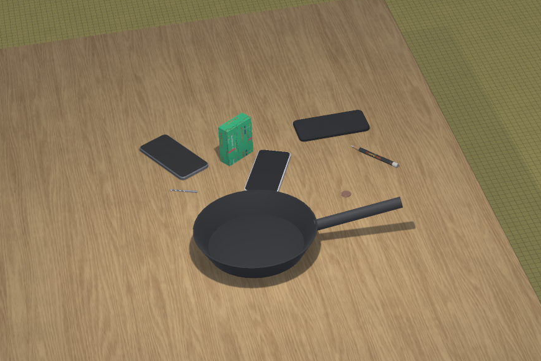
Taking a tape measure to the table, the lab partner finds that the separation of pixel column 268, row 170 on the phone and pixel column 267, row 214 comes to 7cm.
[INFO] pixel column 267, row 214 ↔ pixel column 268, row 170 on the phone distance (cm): 7
